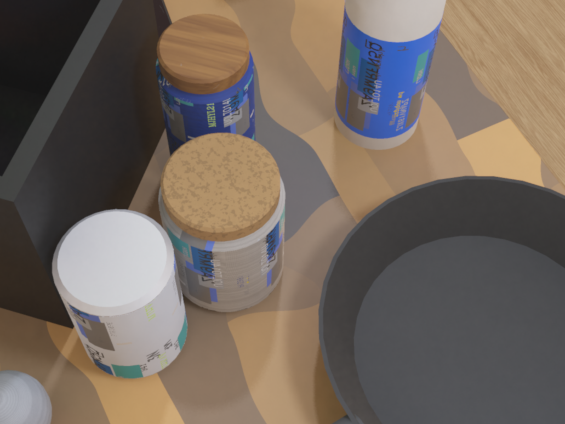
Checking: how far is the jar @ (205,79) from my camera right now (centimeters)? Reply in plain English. The camera sees the jar @ (205,79) at a depth of 57.6 centimeters.
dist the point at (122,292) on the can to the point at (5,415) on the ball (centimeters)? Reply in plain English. The straight-line distance between the point at (122,292) on the can and the point at (5,415) on the ball is 10.9 centimeters.
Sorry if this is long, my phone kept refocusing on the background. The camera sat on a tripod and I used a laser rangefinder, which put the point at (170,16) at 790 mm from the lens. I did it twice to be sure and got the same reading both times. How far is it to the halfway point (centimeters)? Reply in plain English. That would be 39.5 centimeters.
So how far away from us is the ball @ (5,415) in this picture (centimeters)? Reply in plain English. The distance between the lens and the ball @ (5,415) is 54.1 centimeters.
